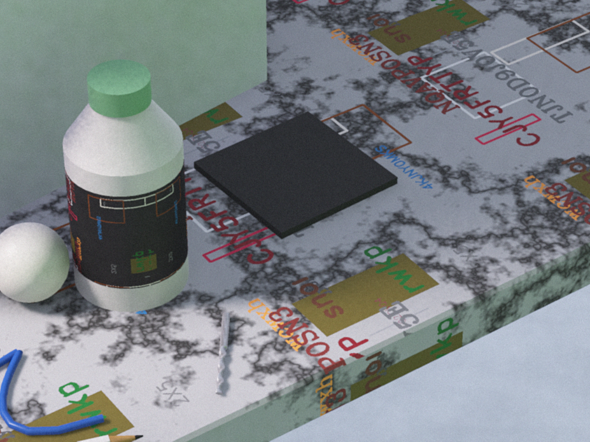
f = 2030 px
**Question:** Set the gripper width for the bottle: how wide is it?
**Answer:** It measures about 0.057 m.

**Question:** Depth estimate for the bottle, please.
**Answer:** Its depth is about 0.964 m.

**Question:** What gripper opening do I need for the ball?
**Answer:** Maybe 0.039 m.

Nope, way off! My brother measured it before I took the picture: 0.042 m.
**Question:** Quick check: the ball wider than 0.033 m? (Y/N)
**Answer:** Y

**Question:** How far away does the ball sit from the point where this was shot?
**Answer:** The depth is 1.069 m.

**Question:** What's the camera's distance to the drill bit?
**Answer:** That's 1.064 m.

